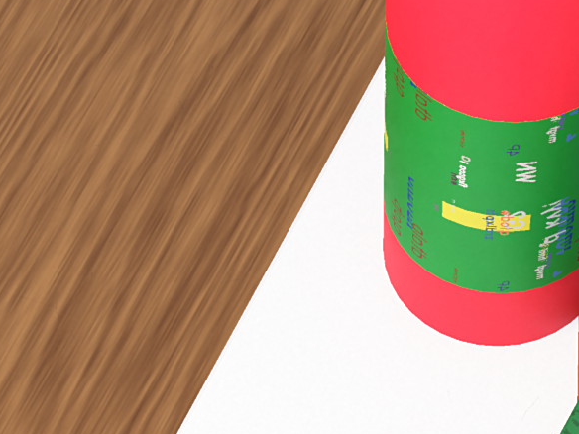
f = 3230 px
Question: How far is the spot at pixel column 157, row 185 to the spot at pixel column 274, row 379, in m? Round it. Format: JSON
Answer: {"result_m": 0.98}

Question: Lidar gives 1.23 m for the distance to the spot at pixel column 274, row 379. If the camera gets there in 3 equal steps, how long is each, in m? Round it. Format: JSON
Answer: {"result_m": 0.41}

